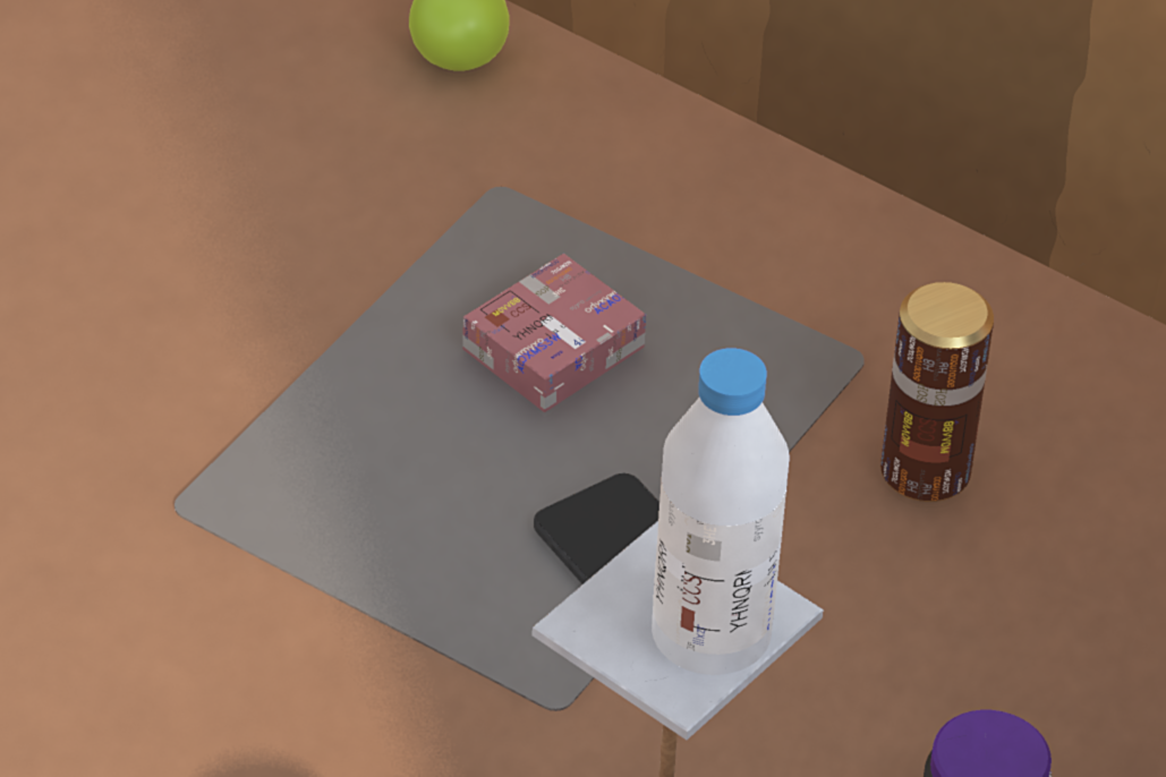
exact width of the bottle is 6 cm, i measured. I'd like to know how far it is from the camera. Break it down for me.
True size ≈ 6.0 cm (given)
Opposite edges: (660, 507), (783, 516)
Size in the image = sqrt((783 - 660)^2 + (516 - 507)^2) = 123 px
Focal length ≈ 3890 px
Depth = focal length * true size / size in the image = 3890 * 6.0 / 123 = 189.8 cm
